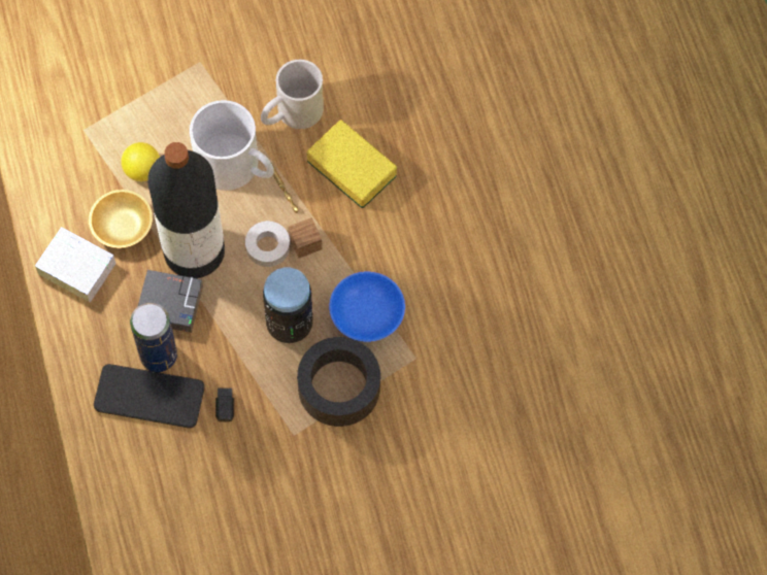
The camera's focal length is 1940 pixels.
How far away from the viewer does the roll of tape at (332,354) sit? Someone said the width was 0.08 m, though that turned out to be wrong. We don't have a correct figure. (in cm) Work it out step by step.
Actual size ~ 11.1 cm
Opposite edges: (297, 381), (379, 381)
Apparent size = 379 - 297 = 82 px
Distance = focal length * actual size / apparent size = 1940 * 11.1 / 82 = 262.6 cm
